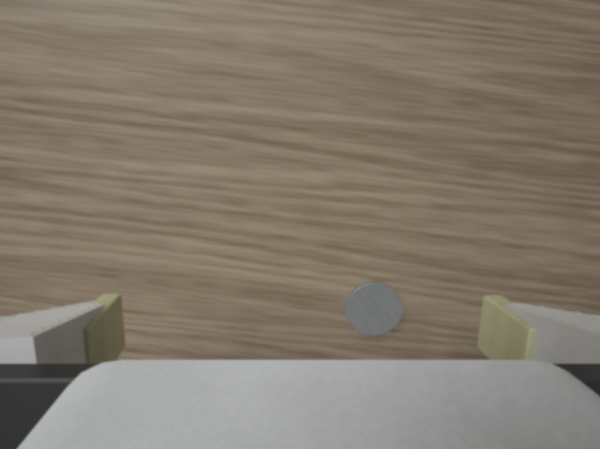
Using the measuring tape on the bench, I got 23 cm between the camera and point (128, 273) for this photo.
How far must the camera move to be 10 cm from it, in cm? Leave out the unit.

13

